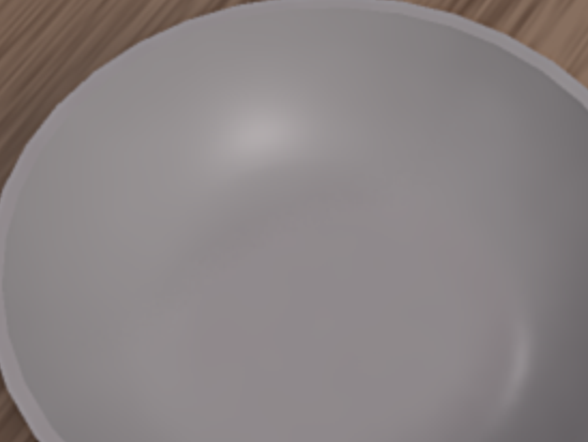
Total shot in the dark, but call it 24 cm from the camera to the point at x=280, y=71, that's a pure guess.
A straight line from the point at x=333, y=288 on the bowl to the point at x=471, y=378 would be 3 cm long.
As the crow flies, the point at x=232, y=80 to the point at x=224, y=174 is 2 cm.
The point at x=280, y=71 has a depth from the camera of 34 cm.
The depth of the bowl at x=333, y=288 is 33 cm.
